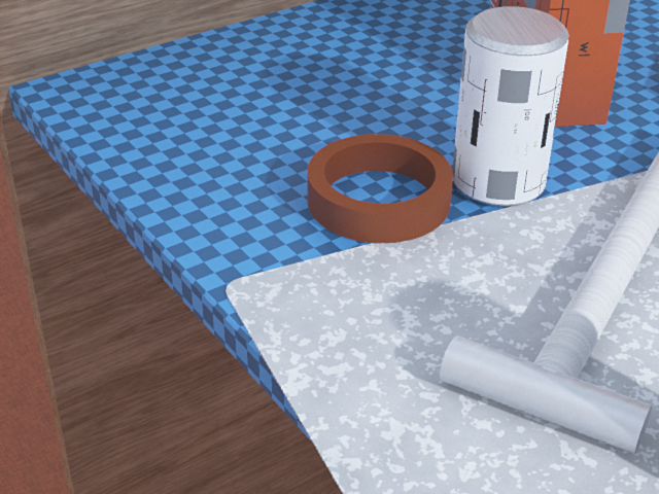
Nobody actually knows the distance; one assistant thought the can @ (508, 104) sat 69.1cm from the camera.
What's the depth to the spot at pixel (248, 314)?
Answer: 65.8cm
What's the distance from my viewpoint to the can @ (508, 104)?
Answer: 70cm
